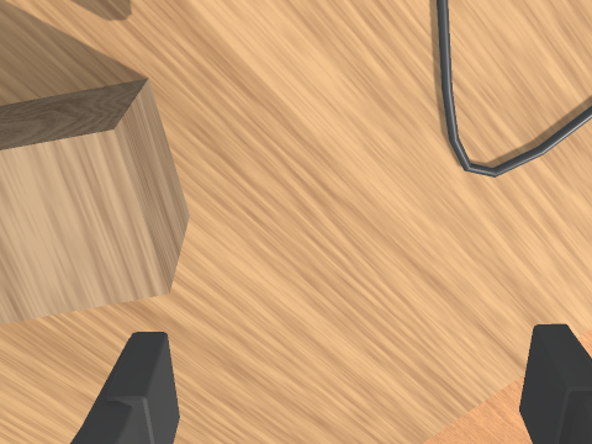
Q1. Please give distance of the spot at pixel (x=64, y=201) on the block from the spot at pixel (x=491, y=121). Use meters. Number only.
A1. 0.141

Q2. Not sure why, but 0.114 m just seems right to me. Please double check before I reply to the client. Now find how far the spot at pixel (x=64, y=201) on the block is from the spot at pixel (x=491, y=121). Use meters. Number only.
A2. 0.141

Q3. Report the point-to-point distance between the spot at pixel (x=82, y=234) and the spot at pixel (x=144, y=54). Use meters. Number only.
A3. 0.064

